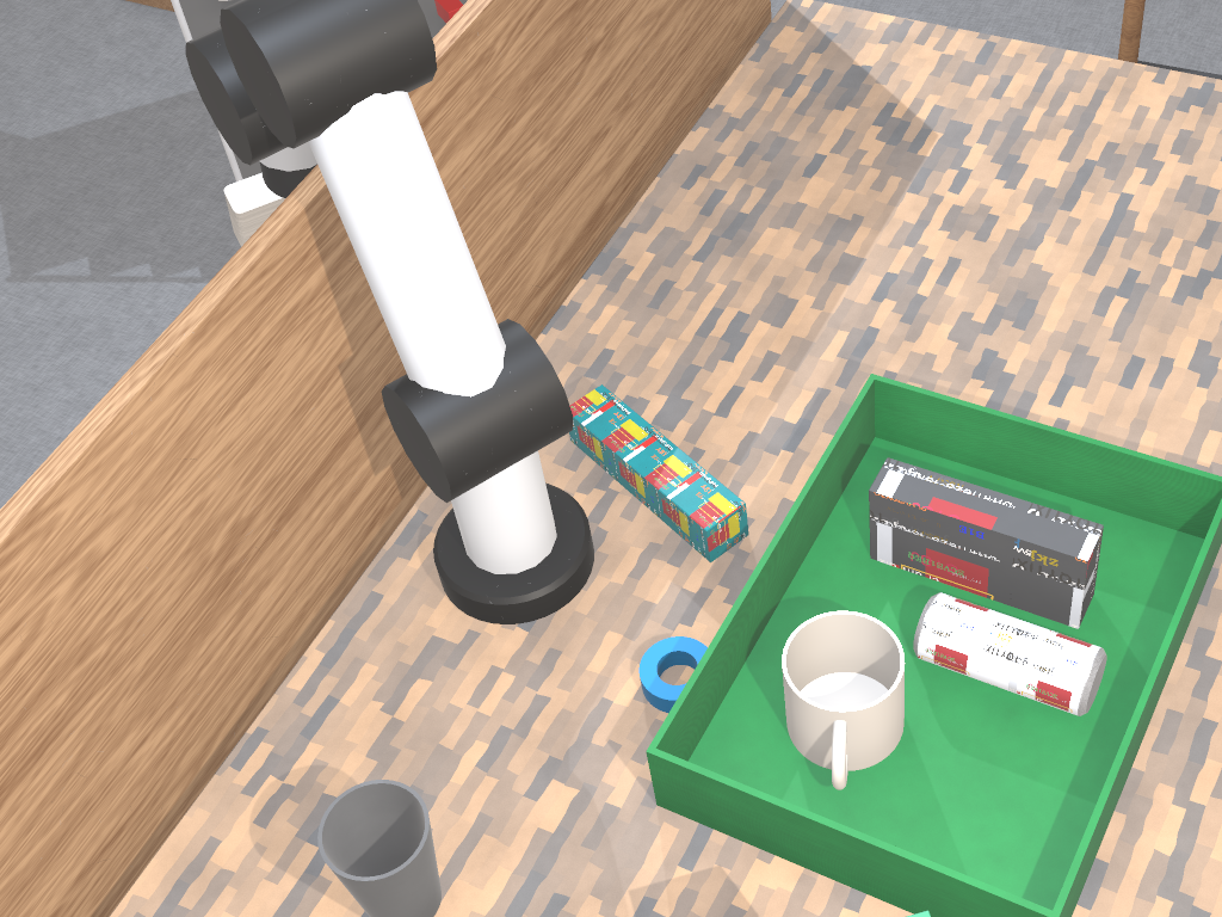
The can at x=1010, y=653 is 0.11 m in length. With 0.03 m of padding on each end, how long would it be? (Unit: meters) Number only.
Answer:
0.17
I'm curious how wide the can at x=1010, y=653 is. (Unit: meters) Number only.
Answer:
0.04
